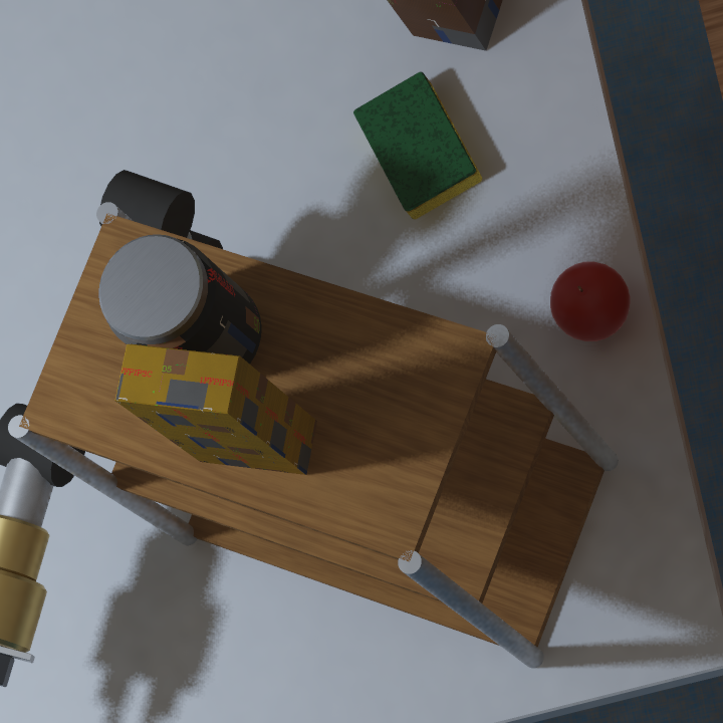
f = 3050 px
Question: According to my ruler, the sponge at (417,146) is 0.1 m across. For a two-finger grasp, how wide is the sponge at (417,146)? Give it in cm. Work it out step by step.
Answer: Physical size = 10.0 cm (your figure)
So the width is 10.0 cm.
